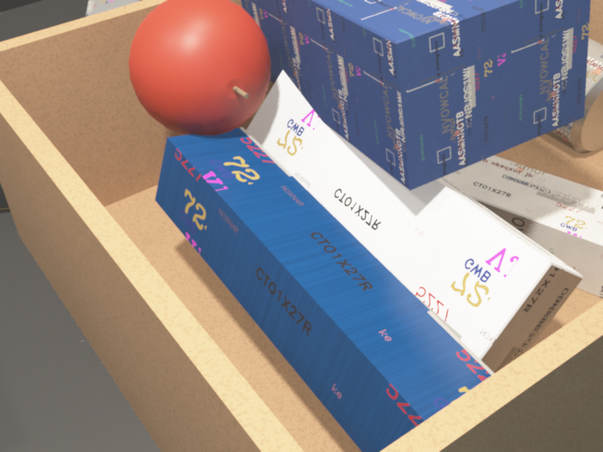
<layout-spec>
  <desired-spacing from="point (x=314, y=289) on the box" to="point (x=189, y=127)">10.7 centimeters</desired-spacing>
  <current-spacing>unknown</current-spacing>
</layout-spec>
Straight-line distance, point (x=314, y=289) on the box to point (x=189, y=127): 11.2 centimeters.
